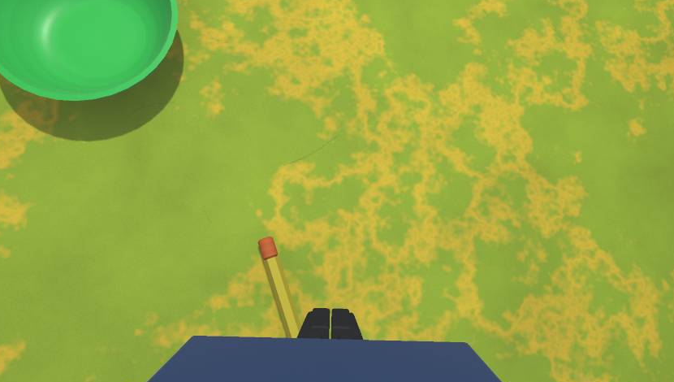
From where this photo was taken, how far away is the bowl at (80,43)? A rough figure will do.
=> 20 centimeters
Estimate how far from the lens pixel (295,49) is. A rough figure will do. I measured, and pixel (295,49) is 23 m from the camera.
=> About 23 centimeters, going by the photo. Is 23 m a typo?
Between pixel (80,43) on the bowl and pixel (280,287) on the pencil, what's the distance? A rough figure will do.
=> 17 centimeters
